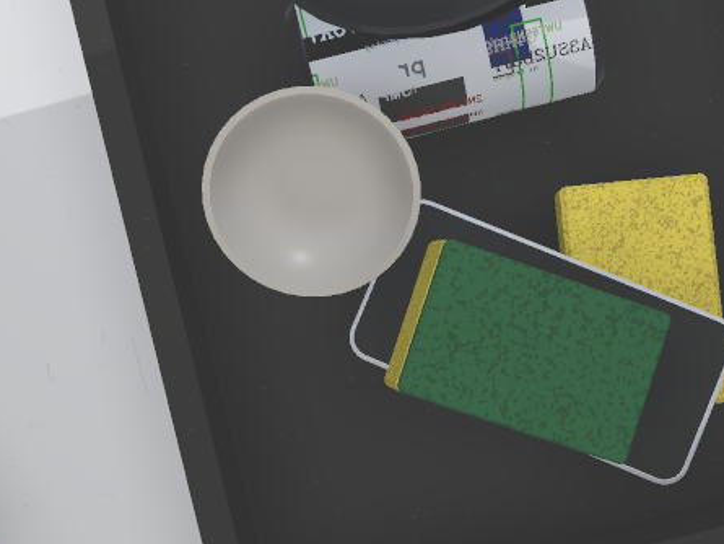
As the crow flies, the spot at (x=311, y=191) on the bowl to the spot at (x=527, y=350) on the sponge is 111 millimeters.
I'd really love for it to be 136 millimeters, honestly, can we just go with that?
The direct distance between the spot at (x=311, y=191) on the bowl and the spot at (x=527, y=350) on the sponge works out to 111 millimeters.
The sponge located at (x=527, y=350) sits 639 millimeters from the camera.
